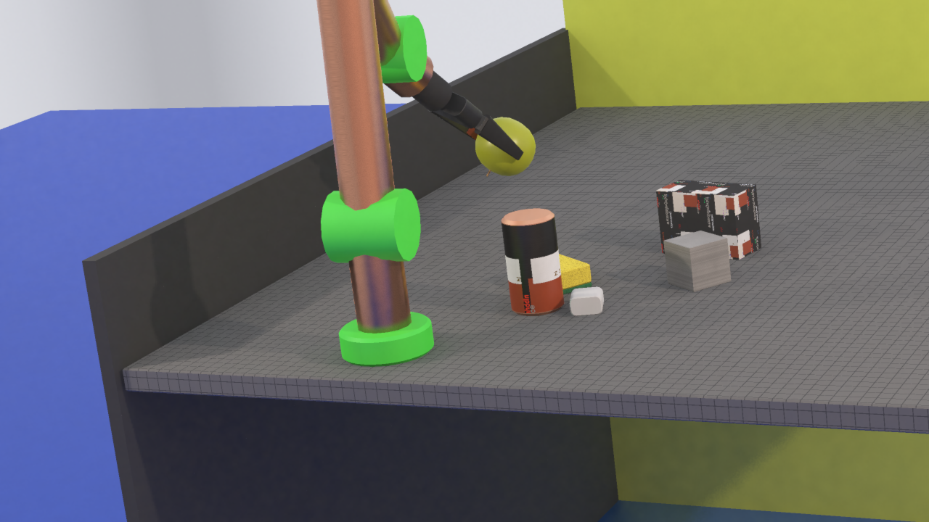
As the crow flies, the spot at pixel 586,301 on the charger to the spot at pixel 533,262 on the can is 0.08 meters.
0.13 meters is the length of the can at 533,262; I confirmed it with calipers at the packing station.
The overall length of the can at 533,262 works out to 0.13 meters.
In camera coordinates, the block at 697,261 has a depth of 2.63 meters.
